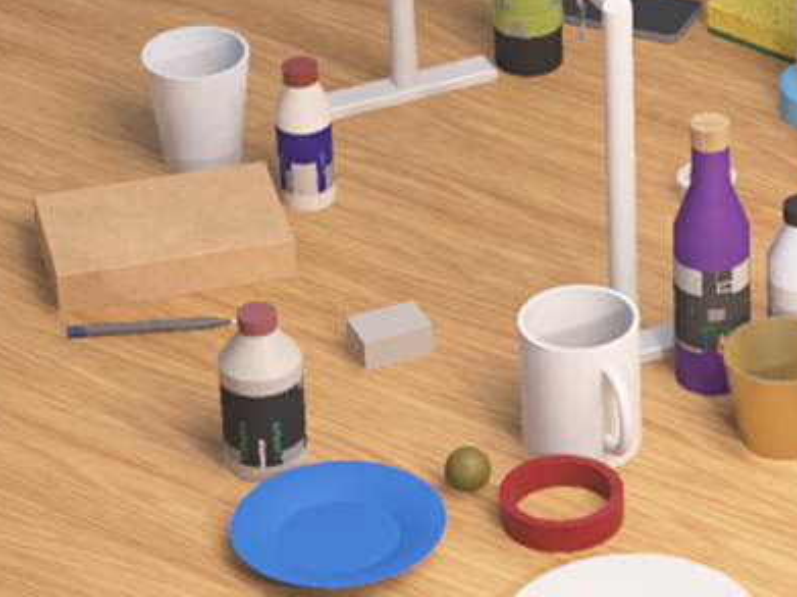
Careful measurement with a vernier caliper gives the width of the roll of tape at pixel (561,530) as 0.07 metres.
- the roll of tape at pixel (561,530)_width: 0.07 metres
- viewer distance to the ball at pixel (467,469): 2.71 metres
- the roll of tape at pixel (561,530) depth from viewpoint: 2.66 metres
